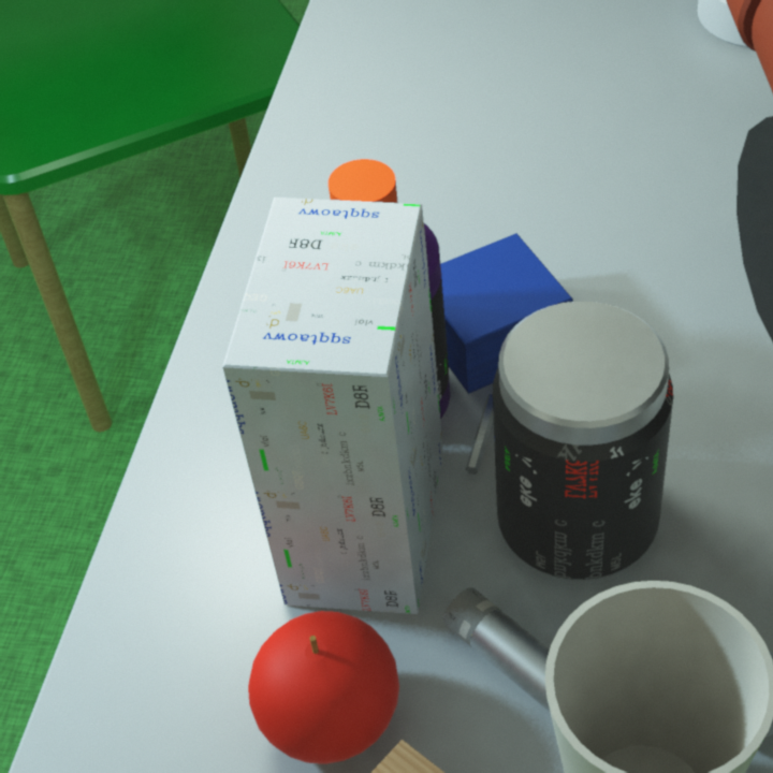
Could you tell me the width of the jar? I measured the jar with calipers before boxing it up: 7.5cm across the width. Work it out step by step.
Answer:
Actual span = 7.5 cm (as stated)
Answer: 7.5 cm
